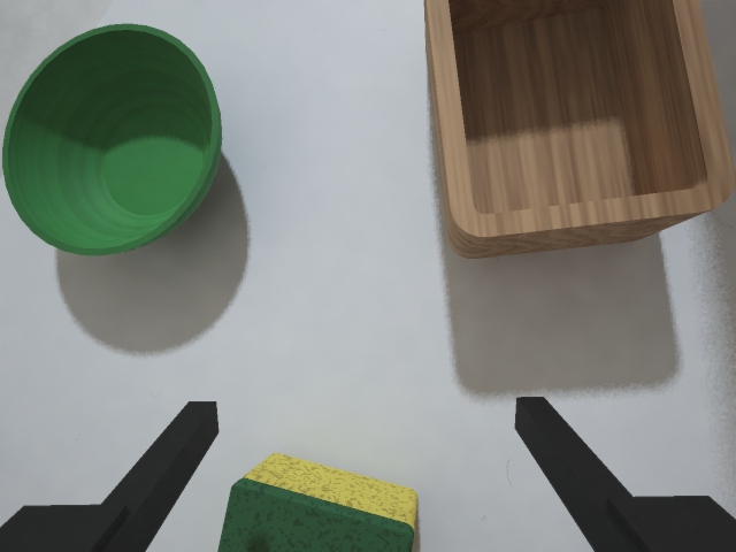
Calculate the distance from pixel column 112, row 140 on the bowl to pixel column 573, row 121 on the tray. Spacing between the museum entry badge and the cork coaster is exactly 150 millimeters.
Around 219 millimeters, point to point.

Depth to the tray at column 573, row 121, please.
178 millimeters from the camera.

